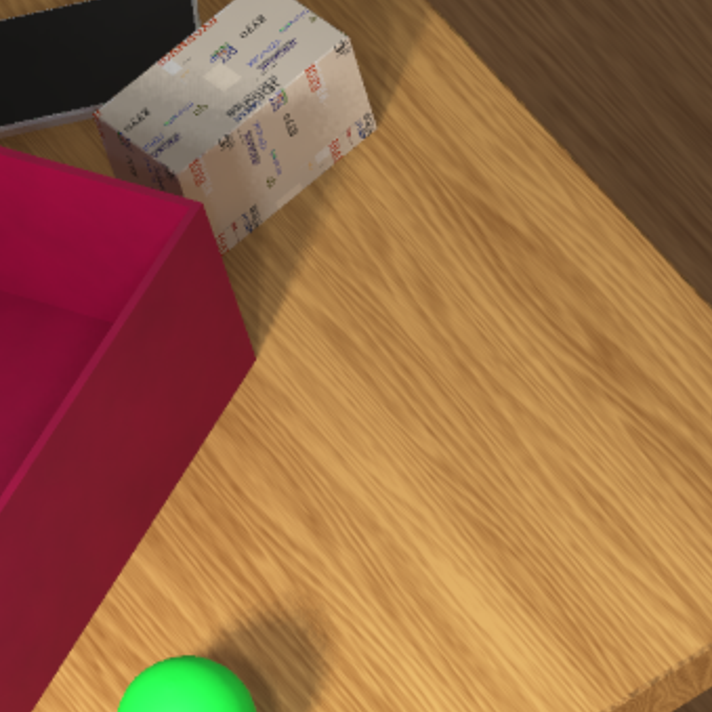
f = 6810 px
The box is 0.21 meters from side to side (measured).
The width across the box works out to 0.21 meters.
